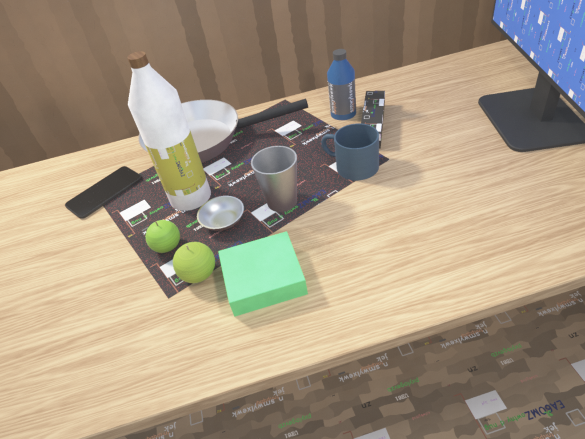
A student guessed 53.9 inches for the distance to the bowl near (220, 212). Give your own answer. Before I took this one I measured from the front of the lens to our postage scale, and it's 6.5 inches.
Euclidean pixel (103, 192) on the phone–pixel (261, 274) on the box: 18.7 inches
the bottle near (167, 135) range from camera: 32.2 inches
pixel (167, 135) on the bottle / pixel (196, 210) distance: 7 inches
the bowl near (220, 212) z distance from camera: 36 inches
